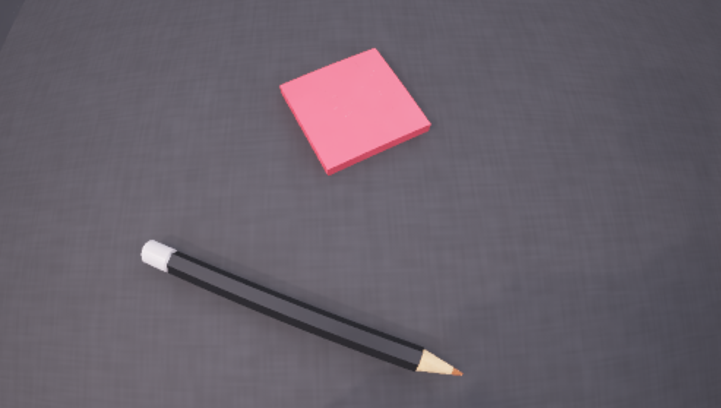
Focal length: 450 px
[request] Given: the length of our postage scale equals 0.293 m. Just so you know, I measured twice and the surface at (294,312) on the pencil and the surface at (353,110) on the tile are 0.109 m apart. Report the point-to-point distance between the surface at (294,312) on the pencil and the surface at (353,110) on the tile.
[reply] 0.109 m
